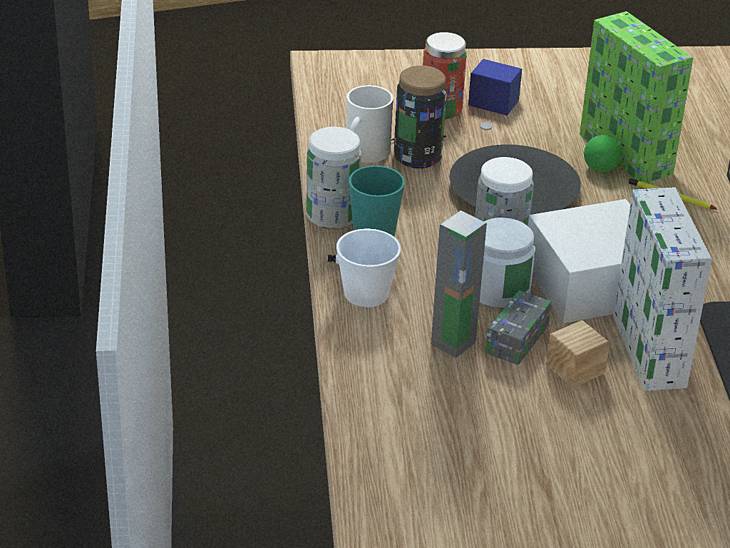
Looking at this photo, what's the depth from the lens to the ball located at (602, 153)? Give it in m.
2.52
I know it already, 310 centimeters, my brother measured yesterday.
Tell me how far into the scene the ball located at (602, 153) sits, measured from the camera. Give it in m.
3.1
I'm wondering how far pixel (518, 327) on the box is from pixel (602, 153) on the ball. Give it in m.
0.55
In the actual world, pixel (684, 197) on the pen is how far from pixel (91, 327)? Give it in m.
1.87
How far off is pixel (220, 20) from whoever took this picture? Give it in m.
5.76
